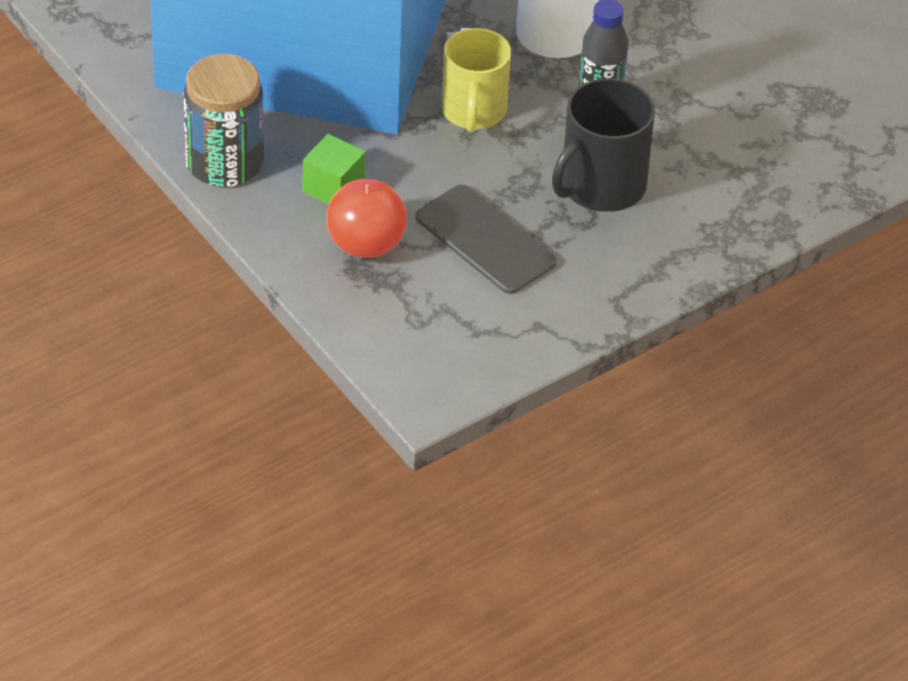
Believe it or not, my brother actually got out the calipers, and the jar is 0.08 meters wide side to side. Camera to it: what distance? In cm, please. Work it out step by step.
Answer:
Actual span ≈ 8.0 cm (as stated)
Edges: (184, 120), (263, 120)
Span in pixels = 263 − 184 = 79 px
Focal length ≈ 3270 px
Distance = focal length × actual span ÷ span in pixels = 3270 × 8.0 ÷ 79 = 331.1 cm
